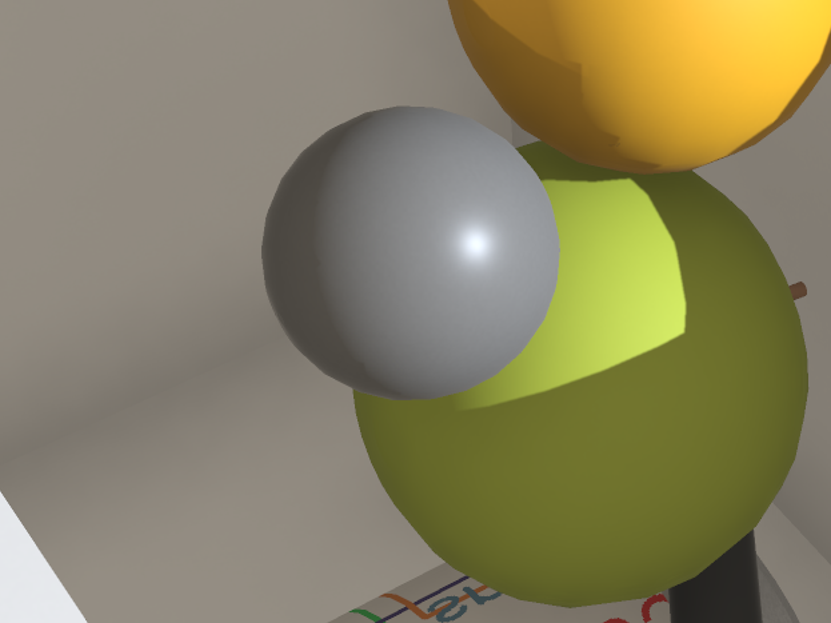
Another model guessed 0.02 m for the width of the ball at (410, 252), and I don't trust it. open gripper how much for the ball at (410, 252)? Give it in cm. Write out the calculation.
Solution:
Depth ≈ 34.2 cm
Edges: (306, 148), (514, 357)
Apparent size = √((514 - 306)² + (357 - 148)²) = 295 px
Focal length ≈ 2590 px
Physical size = depth × apparent size / focal length = 34.2 × 295 / 2590 = 3.9 cm
